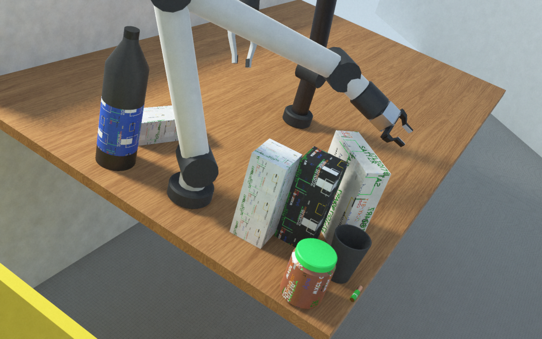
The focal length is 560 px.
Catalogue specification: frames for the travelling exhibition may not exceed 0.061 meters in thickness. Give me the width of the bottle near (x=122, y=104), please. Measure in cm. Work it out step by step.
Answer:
Distance from the camera ≈ 114.1 cm
Opposite edges: (101, 96), (144, 100)
Size in pixels = √((144 - 101)² + (100 - 96)²) = 43 px
Physical size = distance from the camera × size in pixels / focal length = 114.1 × 43 / 560 = 8.8 cm
